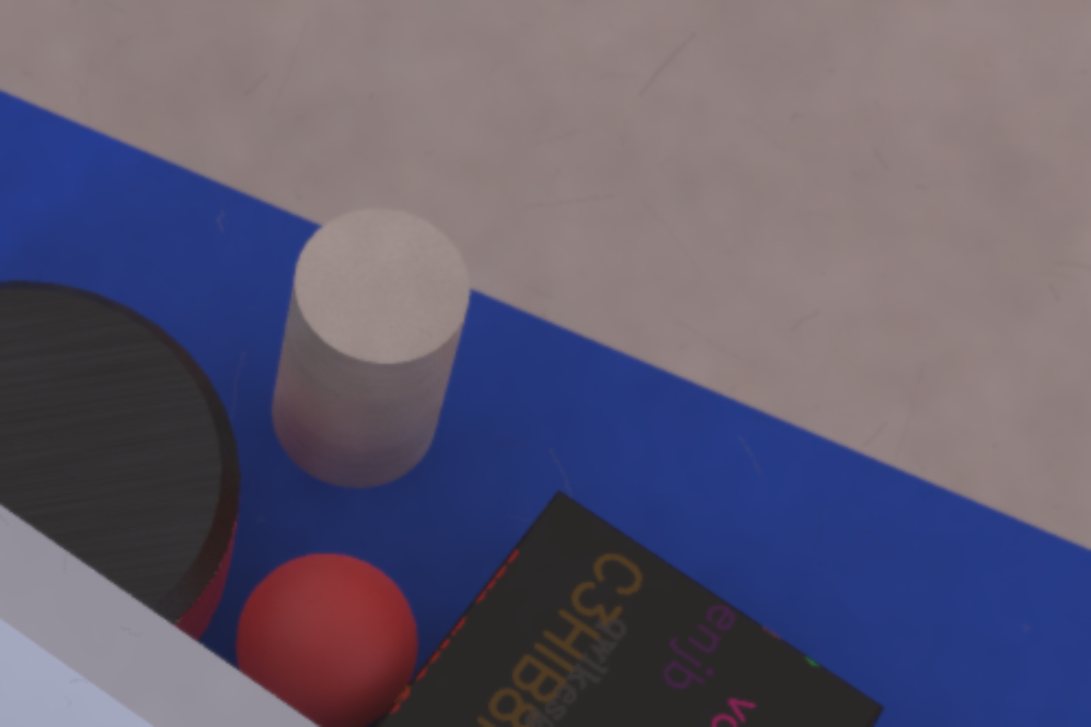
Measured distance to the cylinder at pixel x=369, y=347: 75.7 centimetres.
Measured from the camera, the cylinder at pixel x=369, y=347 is 75.7 centimetres away.
